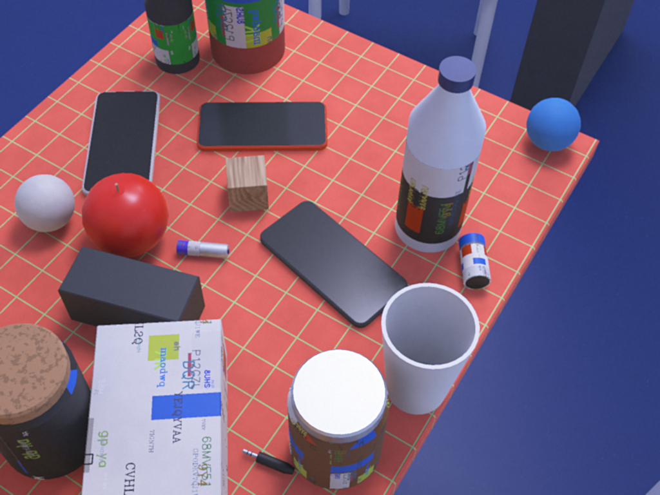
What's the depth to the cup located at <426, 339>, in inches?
Approx. 29.7 inches.
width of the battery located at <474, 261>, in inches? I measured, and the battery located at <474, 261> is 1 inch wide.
1 inch.
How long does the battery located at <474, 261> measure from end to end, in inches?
Approx. 2.2 inches.
